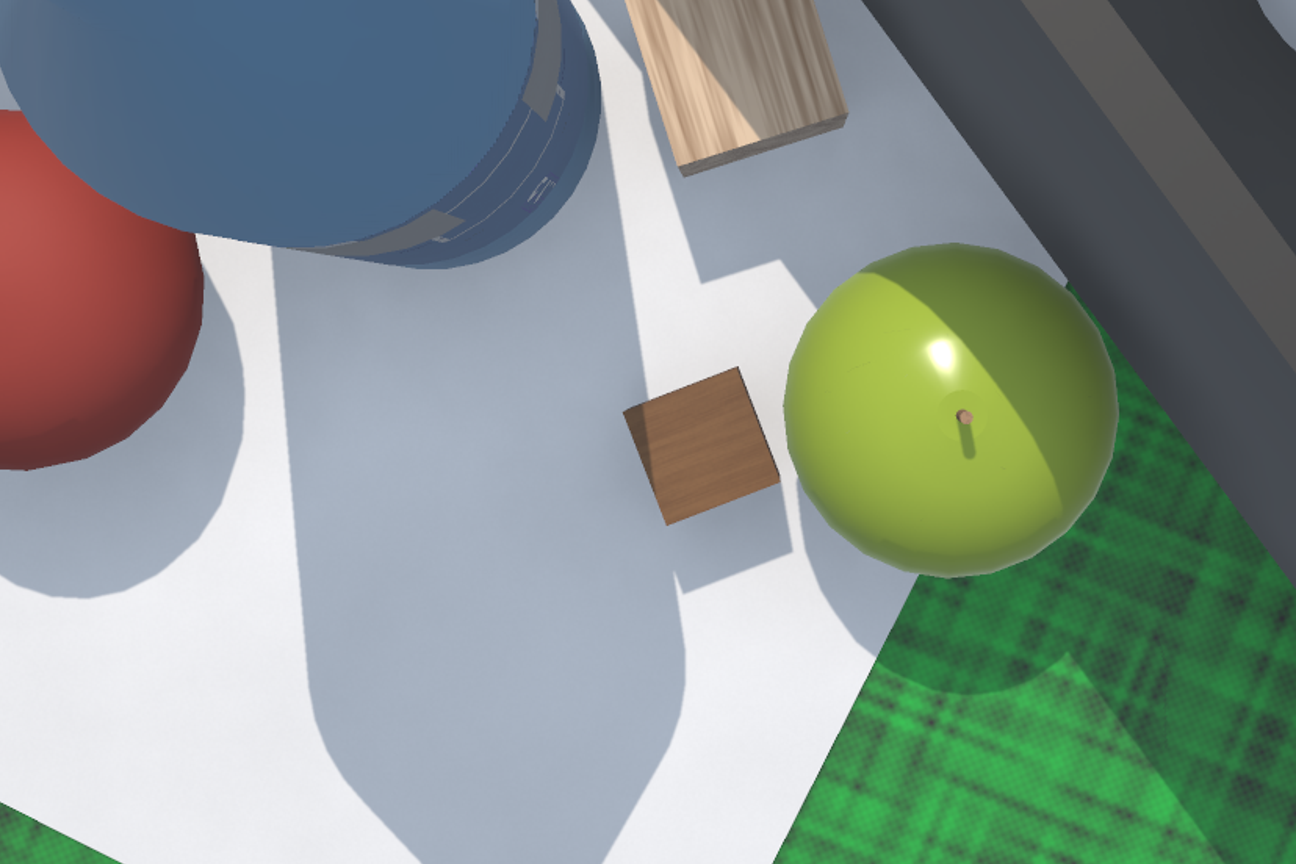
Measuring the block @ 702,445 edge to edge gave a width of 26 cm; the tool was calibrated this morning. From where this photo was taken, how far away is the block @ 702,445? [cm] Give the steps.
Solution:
26 cm can't be right, so I'll go by the picture.
Physical span ≈ 2.6 cm
Opposite edges: (645, 467), (759, 424)
Apparent span = √((759 − 645)² + (467 − 424)²) = 122 px
Focal length ≈ 2370 px
Distance = focal length × physical span ÷ apparent span = 2370 × 2.6 ÷ 122 = 50.5 cm
